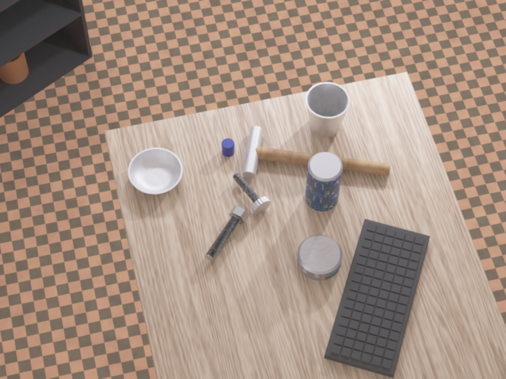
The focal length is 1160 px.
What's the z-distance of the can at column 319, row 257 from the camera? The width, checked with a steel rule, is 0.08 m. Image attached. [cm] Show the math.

Physical span ≈ 8.0 cm (your figure)
Endpoints: (297, 257), (341, 257)
Span in pixels = 341 − 297 = 44 px
Distance from the camera = focal length × physical span ÷ span in pixels = 1160 × 8.0 ÷ 44 = 210.9 cm
